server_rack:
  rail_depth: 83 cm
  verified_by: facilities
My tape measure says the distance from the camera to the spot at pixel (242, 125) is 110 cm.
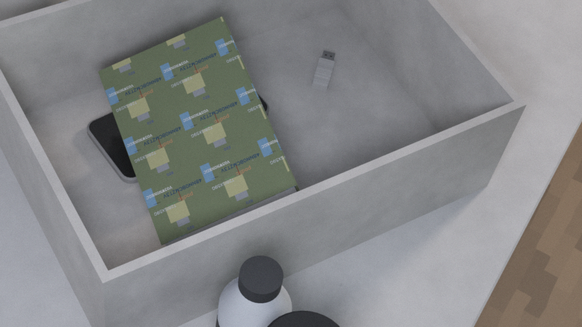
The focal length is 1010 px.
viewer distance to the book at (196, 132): 110.6 cm
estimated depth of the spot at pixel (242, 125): 110 cm
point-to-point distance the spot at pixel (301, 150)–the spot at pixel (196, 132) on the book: 18.2 cm
